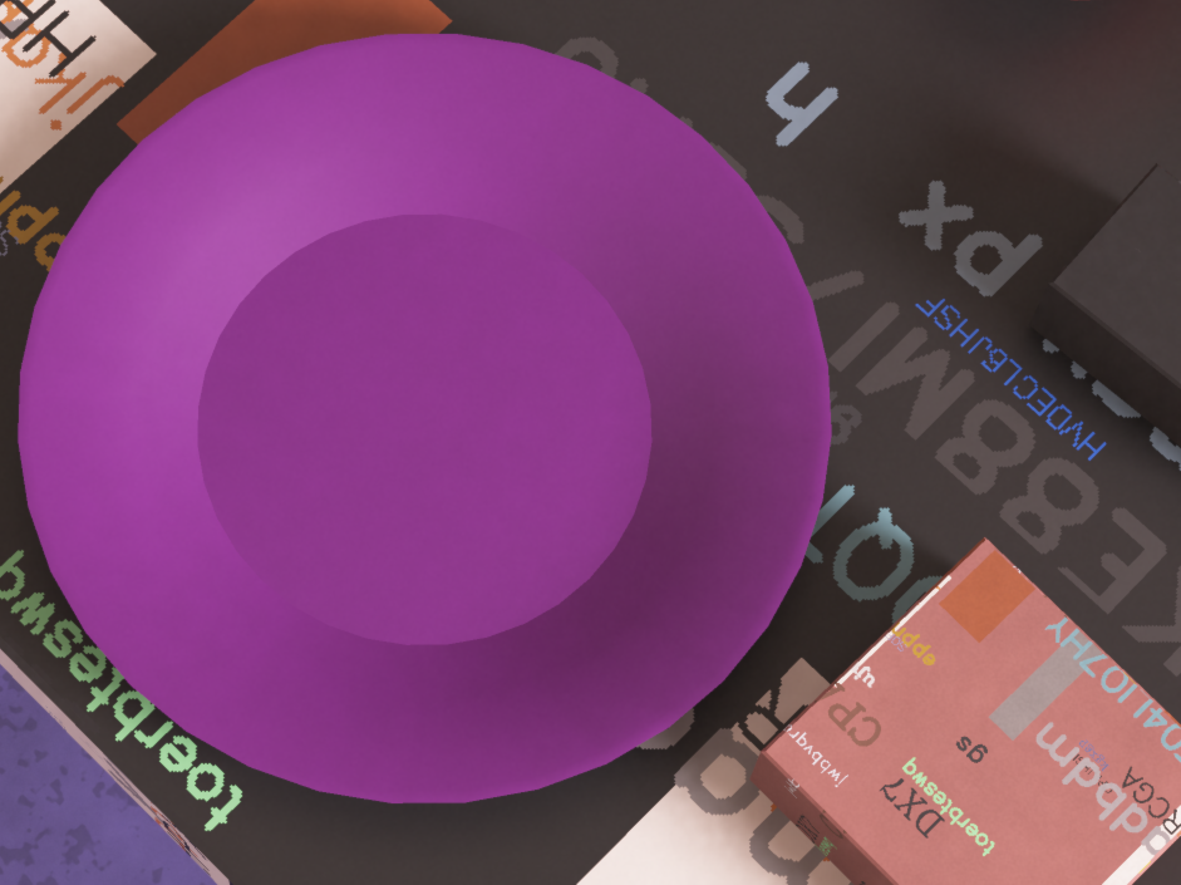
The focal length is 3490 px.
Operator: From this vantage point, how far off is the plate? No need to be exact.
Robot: It's about 86 centimetres away.
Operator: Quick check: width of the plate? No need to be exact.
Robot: Roughly 19 centimetres.
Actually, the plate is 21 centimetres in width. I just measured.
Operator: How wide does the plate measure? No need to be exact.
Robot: I'll go with the given 21 centimetres.
